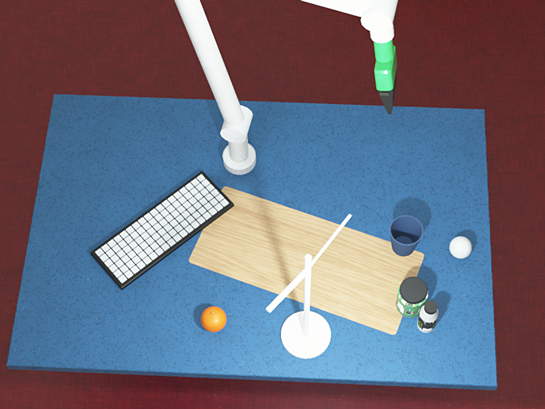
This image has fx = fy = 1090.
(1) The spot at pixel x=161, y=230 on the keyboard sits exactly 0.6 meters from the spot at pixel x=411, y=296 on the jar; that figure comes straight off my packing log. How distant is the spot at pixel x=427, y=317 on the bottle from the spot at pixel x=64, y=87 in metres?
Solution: 1.6
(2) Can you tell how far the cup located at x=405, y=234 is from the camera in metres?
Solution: 2.5
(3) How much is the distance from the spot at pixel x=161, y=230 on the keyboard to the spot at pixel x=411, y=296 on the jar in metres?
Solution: 0.6
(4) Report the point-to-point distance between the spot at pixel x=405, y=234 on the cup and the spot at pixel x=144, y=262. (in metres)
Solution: 0.6
